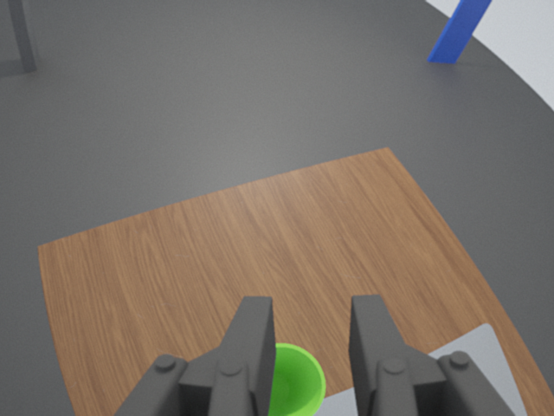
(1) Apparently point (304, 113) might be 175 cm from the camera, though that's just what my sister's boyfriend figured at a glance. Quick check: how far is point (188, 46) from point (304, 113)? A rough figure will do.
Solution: ~91 cm
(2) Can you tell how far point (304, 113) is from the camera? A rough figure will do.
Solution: ~167 cm
